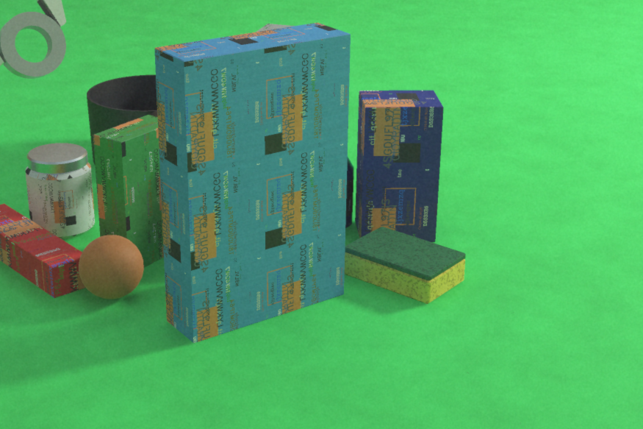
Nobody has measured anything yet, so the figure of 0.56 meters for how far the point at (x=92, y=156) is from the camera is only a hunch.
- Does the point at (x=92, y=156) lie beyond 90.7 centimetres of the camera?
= yes
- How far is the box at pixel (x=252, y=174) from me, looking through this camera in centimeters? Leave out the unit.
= 105.2
